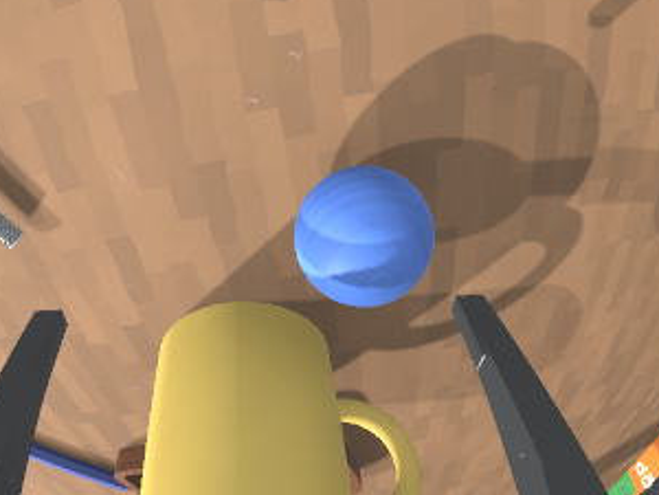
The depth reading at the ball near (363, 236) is 4.5 inches.
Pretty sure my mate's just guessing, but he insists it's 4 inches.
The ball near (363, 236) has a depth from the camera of 4.5 inches.
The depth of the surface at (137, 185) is 5.3 inches.
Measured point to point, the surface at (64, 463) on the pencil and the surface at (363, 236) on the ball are 9.2 inches apart.
